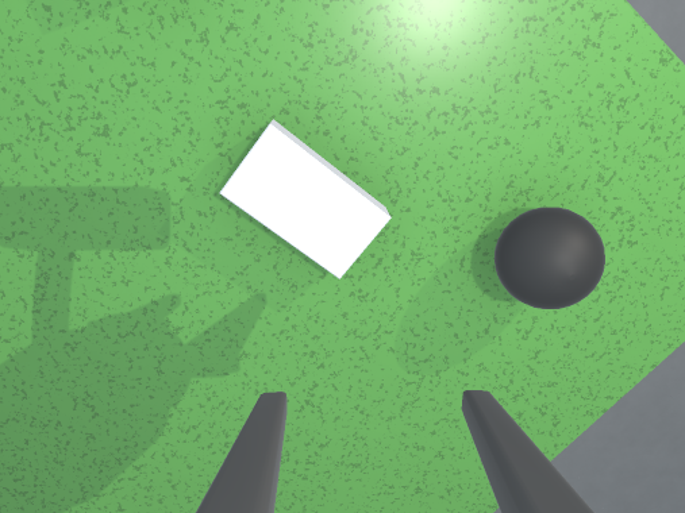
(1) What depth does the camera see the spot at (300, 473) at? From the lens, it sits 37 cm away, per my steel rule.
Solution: 37 cm.
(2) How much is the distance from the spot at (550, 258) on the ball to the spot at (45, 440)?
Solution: About 34.9 cm.
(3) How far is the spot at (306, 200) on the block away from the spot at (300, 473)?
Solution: About 21.3 cm.
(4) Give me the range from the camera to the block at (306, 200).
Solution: About 27.4 cm.
